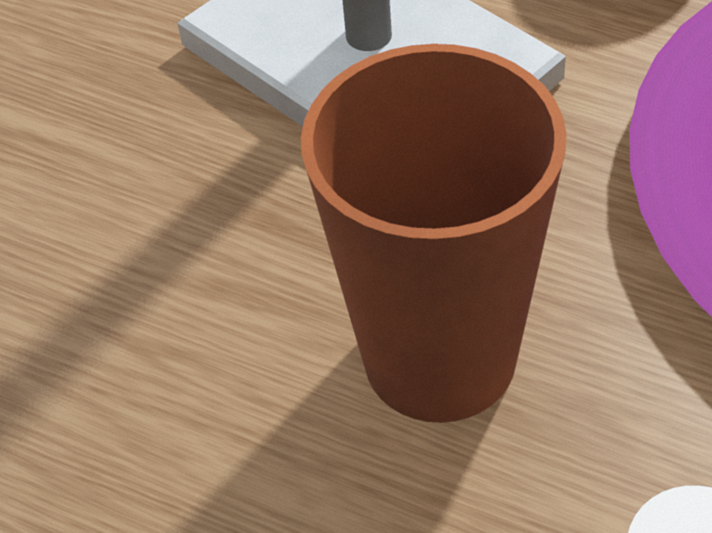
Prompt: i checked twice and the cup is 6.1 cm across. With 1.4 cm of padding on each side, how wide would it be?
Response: 8.9 cm.

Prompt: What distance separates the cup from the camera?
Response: About 39.4 cm.

